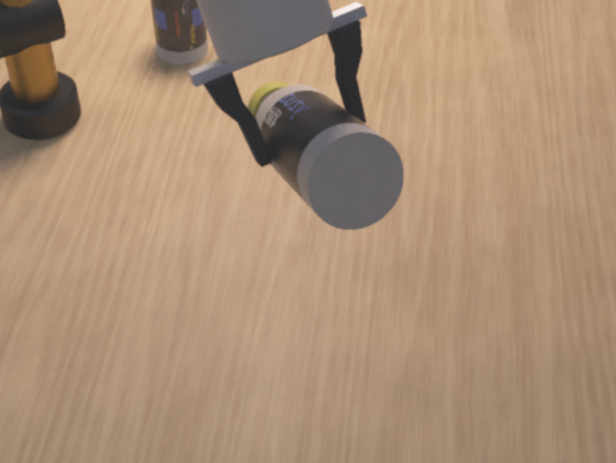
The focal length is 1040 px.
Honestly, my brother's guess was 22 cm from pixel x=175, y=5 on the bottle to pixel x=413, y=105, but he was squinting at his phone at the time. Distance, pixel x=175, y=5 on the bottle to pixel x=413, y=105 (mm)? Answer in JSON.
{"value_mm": 256}

